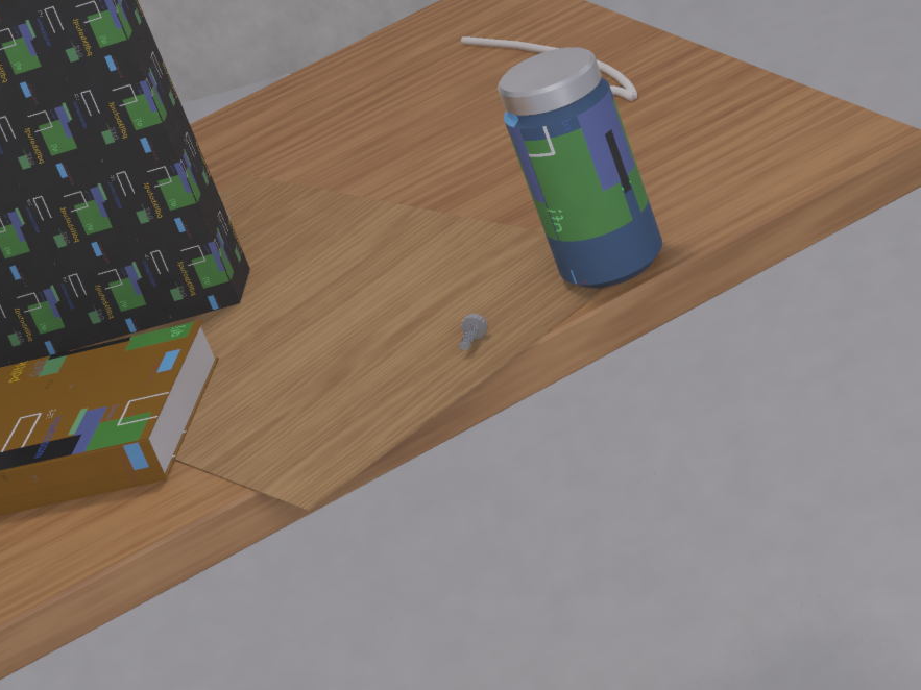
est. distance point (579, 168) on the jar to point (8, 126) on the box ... 0.37 meters
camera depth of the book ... 1.37 meters
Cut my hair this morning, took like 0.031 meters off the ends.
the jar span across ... 0.06 meters
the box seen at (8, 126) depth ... 1.46 meters
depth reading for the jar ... 1.3 meters
